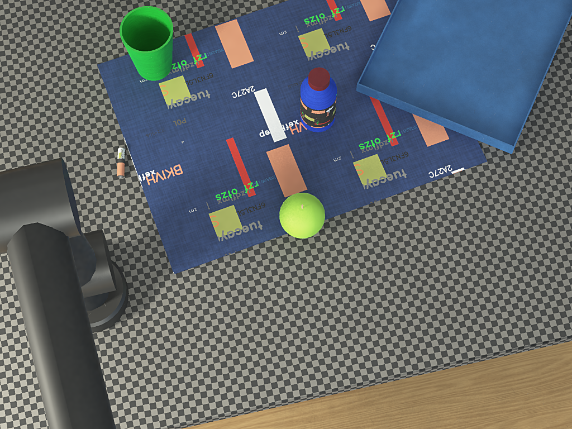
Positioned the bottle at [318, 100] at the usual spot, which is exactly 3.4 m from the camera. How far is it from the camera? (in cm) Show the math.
Depth ≈ 340.0 cm (as stated)
There's nothing to calculate: the depth is 340.0 cm.
